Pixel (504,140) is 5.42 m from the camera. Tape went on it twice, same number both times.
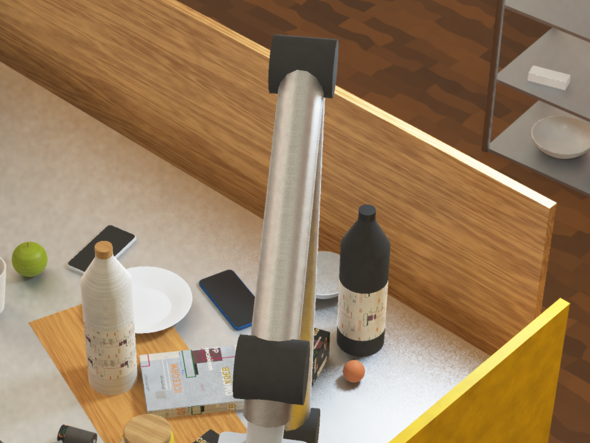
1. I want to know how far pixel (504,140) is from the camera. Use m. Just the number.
5.42
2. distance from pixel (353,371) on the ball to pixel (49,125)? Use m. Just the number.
1.08
